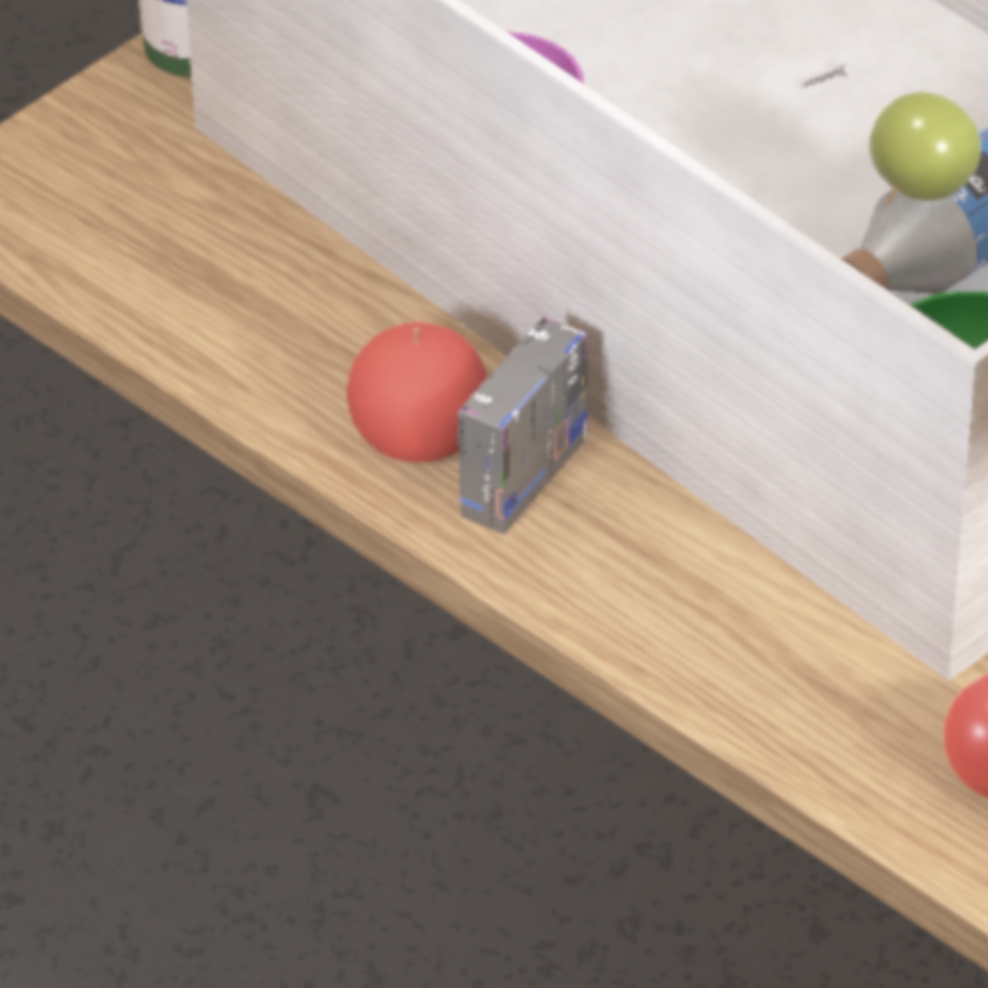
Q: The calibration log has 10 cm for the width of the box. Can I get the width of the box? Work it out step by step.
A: Actual size = 10.0 cm (your figure)
There's nothing to calculate: the width is 10.0 cm.
